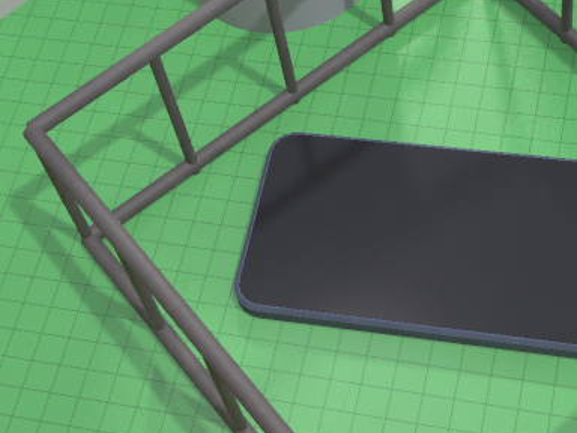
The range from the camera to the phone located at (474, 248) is 46.8 cm.
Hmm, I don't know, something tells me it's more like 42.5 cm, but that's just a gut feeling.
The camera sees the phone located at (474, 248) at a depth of 46.8 cm.
